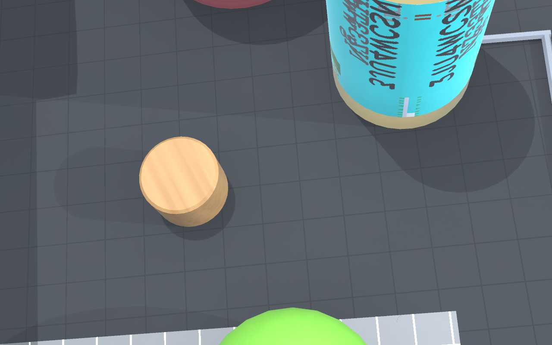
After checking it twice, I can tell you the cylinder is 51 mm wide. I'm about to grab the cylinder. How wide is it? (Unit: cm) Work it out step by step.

Physical size ≈ 5.1 cm, as given
So the width is 5.1 cm.
